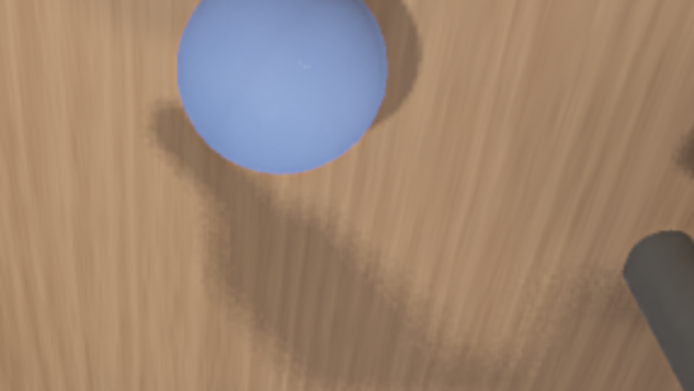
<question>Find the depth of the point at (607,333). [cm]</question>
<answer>25.5 cm.</answer>
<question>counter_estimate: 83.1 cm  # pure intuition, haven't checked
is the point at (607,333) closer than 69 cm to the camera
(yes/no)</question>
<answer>Yes.</answer>
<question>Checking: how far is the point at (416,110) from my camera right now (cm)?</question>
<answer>21.2 cm.</answer>
